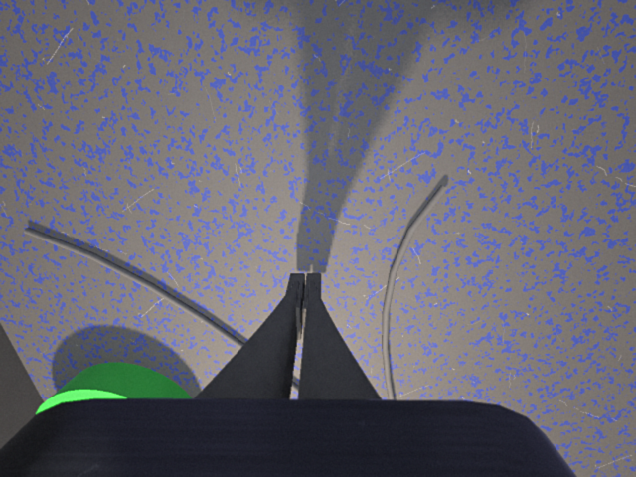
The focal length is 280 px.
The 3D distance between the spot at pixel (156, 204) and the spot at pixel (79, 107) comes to 6.1 centimetres.
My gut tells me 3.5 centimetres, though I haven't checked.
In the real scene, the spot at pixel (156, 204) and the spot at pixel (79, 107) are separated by 6.1 centimetres, point to point.
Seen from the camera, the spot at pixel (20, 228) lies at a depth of 17.1 centimetres.
